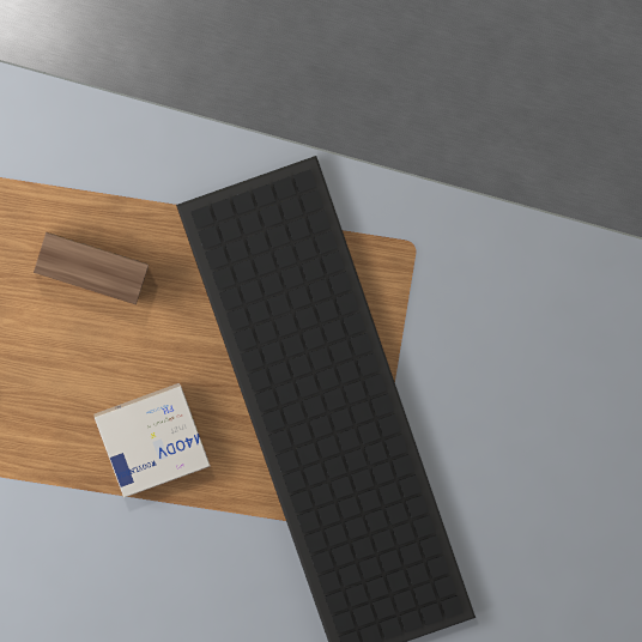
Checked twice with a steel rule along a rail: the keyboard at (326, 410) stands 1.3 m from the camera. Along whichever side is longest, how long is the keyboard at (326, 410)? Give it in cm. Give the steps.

Depth = 130.0 cm (from the question)
Edge pixels: (246, 179), (406, 641)
Span in the image = √((406 − 246)² + (641 − 179)²) = 489 px
Focal length ≈ 1730 px
True span = depth × span in the image ÷ focal length = 130.0 × 489 ÷ 1730 = 36.7 cm
